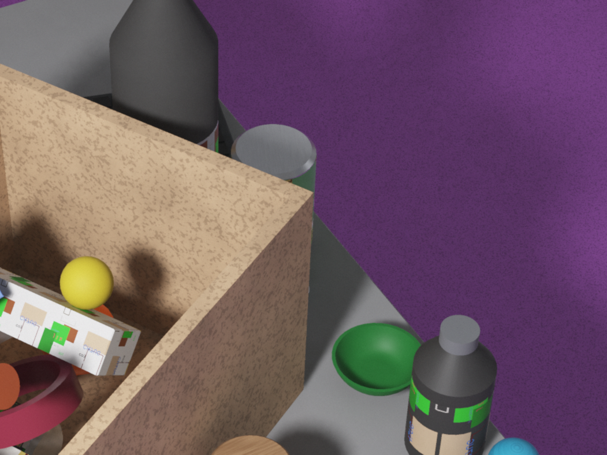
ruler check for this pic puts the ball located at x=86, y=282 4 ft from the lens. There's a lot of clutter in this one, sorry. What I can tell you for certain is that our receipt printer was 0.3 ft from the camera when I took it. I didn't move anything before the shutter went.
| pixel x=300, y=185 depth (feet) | 4.7 |
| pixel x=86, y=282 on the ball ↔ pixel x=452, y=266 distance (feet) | 4.1 |
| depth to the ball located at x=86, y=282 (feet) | 4 |
